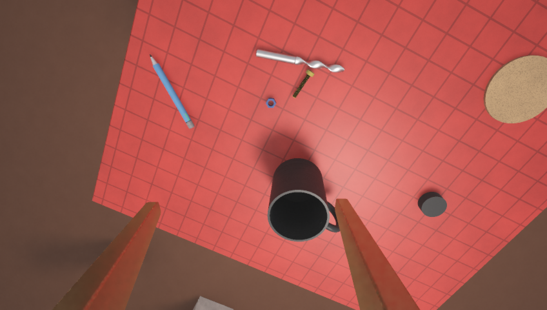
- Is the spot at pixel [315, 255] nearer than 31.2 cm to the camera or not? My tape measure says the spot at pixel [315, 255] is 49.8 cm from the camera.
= Nope.
